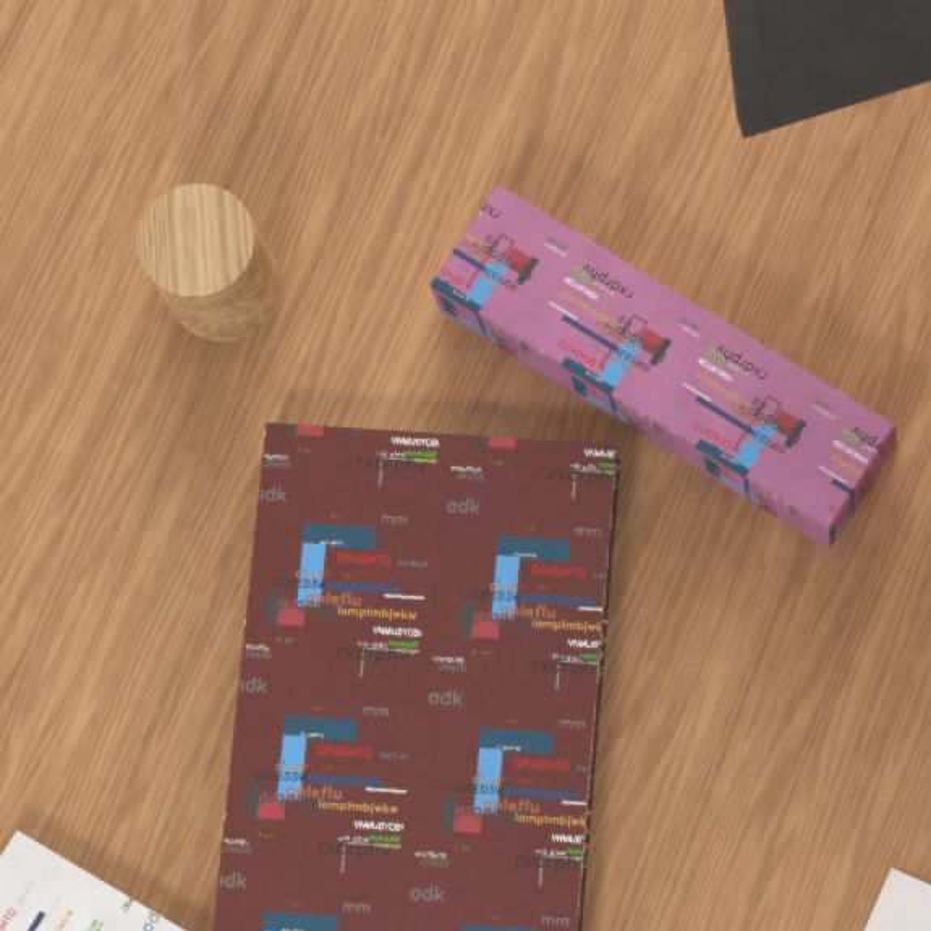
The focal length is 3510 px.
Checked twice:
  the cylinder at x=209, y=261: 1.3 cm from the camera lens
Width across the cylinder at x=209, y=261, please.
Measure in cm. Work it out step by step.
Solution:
1.3 cm can't be right, so I'll go by the picture.
Distance ≈ 131.1 cm
Opposite edges: (162, 294), (258, 230)
Span in pixels = √((258 − 162)² + (294 − 230)²) = 115 px
Real span = distance × span in pixels / focal length = 131.1 × 115 / 3510 = 4.3 cm
